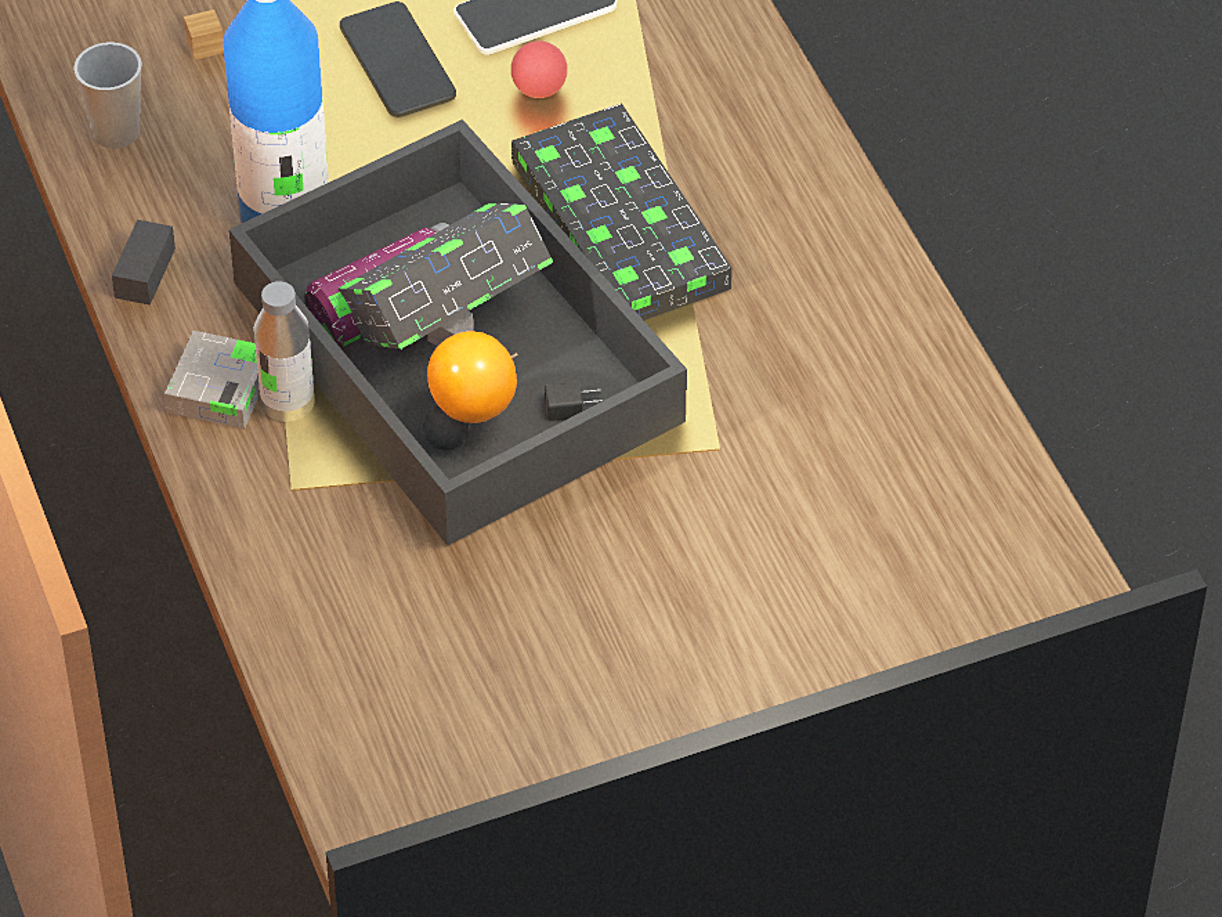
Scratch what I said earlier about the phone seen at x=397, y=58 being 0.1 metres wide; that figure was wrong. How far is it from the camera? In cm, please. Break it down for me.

Actual span ~ 7.1 cm
Opposite edges: (368, 75), (427, 41)
Span in pixels = sqrt((427 - 368)**2 + (75 - 41)**2) = 68 px
Focal length ~ 3930 px
Depth = focal length * actual span / span in pixels = 3930 * 7.1 / 68 = 410.3 cm
